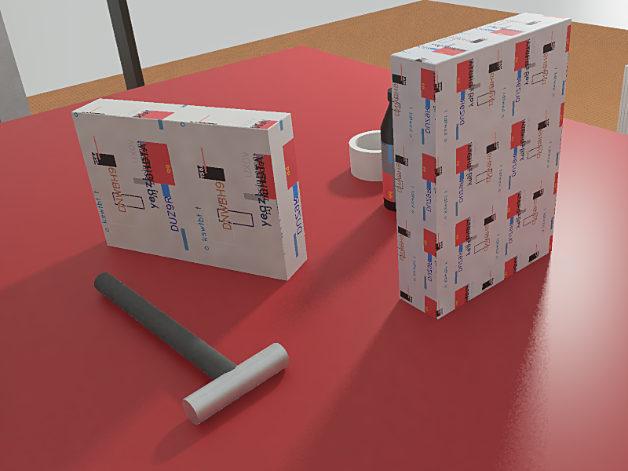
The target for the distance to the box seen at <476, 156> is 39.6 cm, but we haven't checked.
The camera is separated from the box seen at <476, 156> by 69.2 cm.
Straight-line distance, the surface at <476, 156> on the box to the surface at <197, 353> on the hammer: 34.4 cm.
